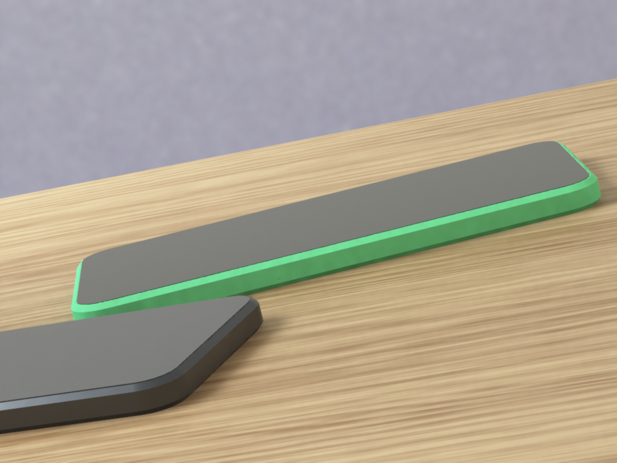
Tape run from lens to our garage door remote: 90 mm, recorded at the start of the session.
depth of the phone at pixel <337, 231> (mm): 689
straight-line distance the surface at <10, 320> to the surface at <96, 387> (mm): 138
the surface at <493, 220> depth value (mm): 674
